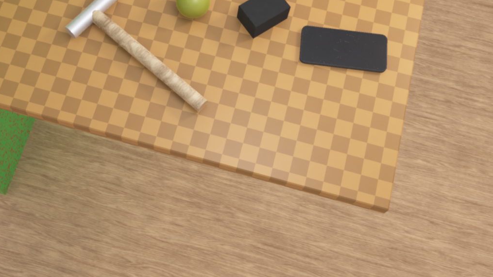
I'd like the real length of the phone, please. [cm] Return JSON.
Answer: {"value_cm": 15.1}
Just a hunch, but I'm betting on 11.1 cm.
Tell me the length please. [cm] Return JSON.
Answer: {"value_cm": 15.1}
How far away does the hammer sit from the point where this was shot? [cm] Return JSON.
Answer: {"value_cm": 111.3}
